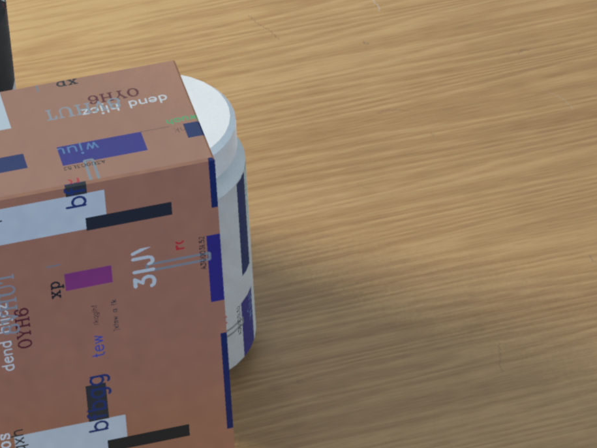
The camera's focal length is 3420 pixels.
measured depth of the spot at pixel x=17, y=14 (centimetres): 151
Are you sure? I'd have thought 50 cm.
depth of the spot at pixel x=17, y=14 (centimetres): 151
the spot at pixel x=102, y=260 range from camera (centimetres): 112
